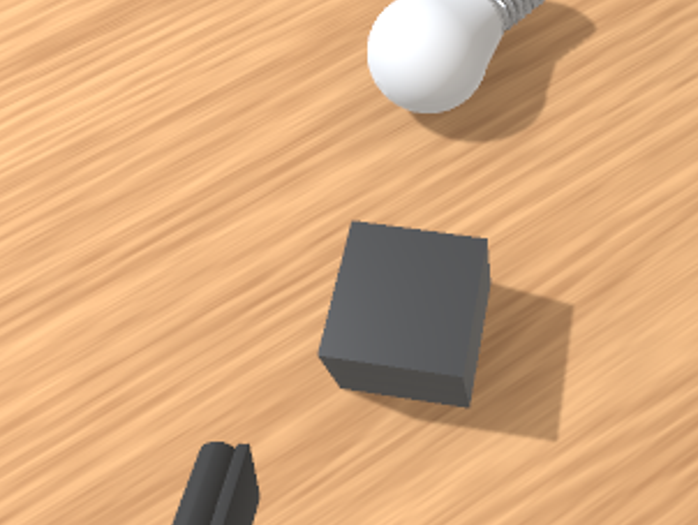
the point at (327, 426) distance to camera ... 340 mm
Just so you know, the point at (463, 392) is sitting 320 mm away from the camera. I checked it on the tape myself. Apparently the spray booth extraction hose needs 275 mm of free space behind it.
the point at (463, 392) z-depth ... 320 mm
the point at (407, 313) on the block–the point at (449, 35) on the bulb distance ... 115 mm
